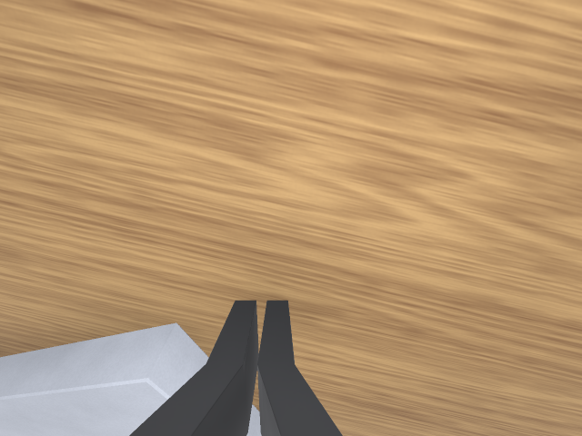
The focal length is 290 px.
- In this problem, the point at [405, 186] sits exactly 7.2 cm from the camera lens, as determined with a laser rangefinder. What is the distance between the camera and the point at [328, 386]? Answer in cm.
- 12.9 cm
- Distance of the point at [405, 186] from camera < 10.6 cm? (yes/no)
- yes
